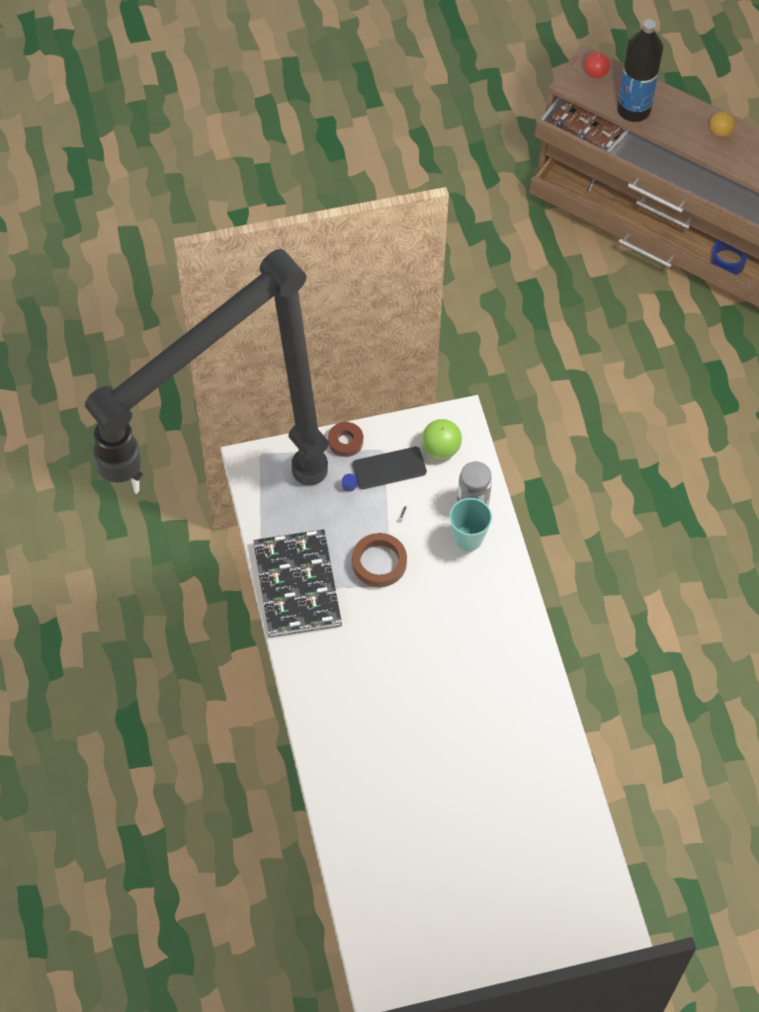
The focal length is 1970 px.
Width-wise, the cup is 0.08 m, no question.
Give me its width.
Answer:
0.08 m
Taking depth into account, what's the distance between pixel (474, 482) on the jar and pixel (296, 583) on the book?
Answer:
0.4 m
